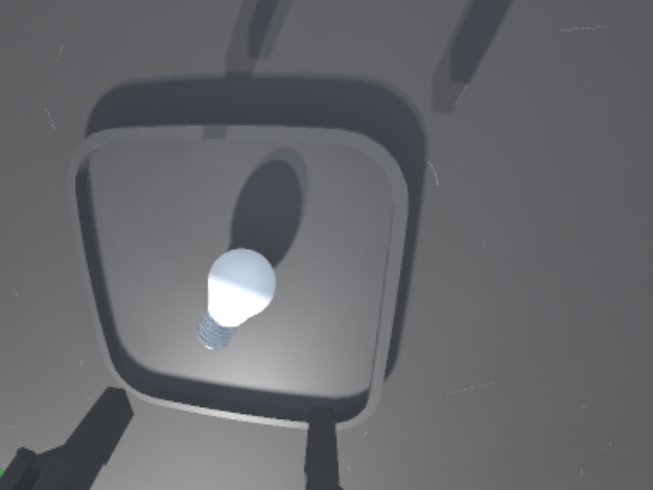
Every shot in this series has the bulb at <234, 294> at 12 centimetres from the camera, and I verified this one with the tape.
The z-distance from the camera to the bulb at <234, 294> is 12 centimetres.
